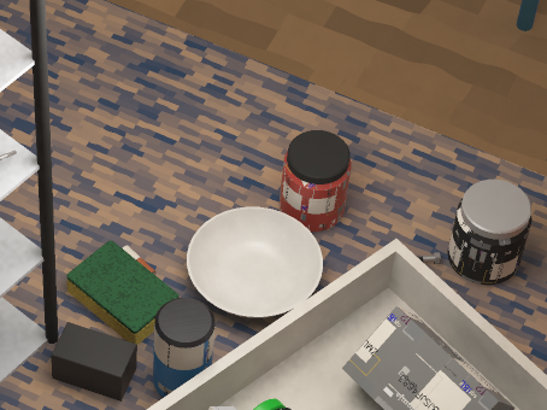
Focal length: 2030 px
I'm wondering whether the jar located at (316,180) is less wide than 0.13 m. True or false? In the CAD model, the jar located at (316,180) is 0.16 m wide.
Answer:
false
